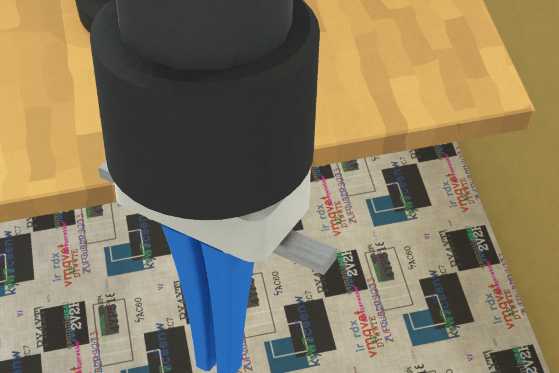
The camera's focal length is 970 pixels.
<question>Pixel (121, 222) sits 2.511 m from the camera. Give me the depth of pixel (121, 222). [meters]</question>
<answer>2.511</answer>
